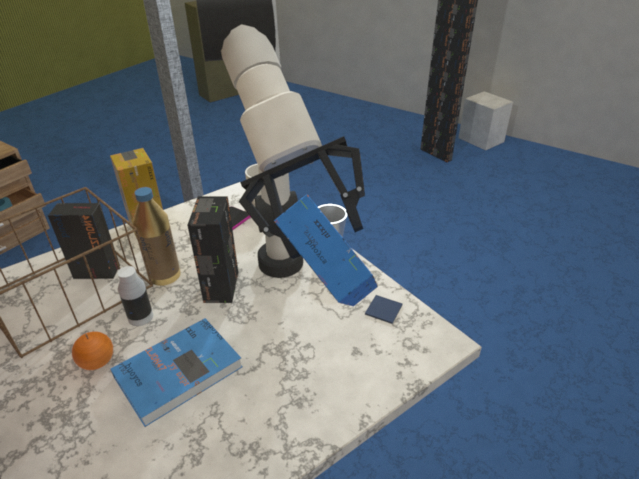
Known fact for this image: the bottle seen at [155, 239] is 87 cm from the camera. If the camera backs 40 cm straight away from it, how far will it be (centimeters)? 127 cm
